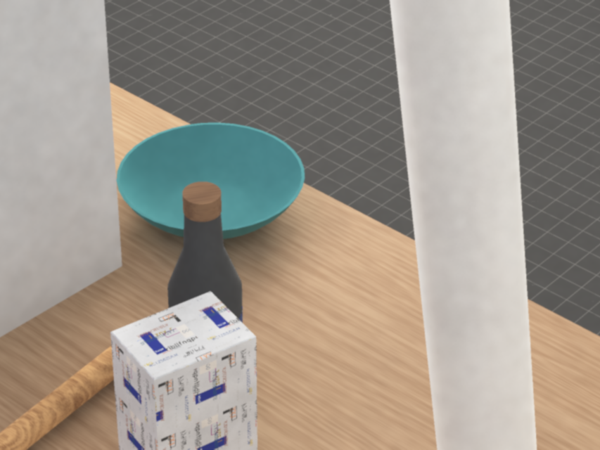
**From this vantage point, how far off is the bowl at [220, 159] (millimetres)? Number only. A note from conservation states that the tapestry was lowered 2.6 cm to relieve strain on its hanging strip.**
1815

